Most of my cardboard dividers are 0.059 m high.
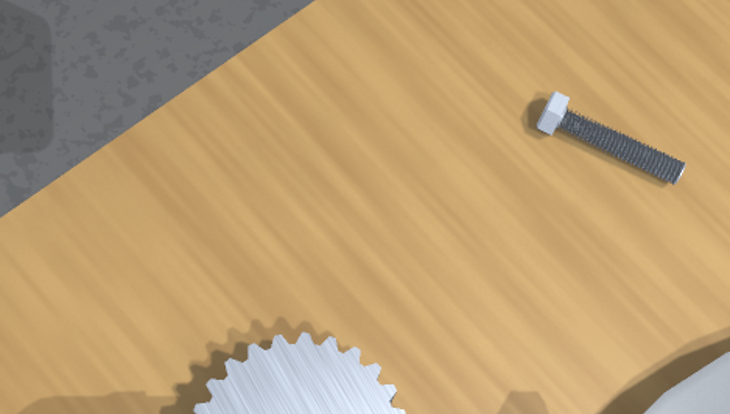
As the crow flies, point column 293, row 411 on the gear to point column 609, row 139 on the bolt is 0.13 m.
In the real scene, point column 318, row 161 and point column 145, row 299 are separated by 0.07 m, point to point.
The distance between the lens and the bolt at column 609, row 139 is 0.27 m.
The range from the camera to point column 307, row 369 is 0.22 m.
